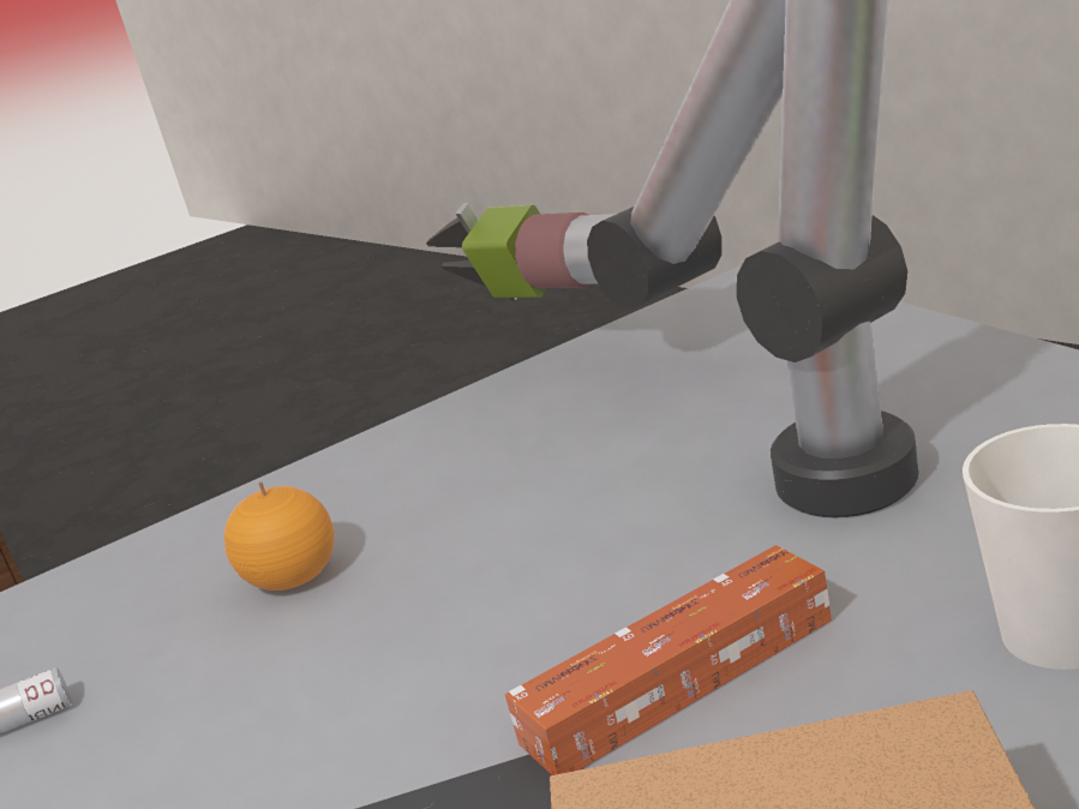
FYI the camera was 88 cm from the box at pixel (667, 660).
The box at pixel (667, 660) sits 88 cm from the camera.
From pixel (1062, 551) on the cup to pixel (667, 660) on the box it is 25 cm.
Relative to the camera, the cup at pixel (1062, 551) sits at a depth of 81.1 cm.
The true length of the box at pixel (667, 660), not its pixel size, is 23.3 cm.
